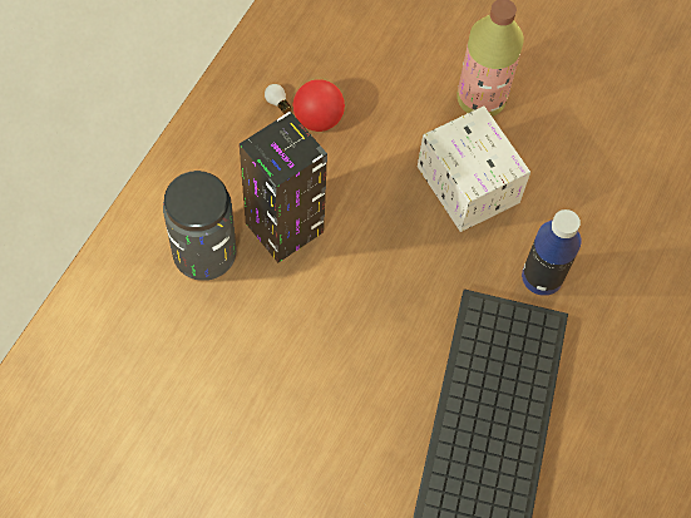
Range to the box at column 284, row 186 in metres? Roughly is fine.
1.4
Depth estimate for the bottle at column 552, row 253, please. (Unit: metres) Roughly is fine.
1.4
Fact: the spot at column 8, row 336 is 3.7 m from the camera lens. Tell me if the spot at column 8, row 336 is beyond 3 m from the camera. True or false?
true
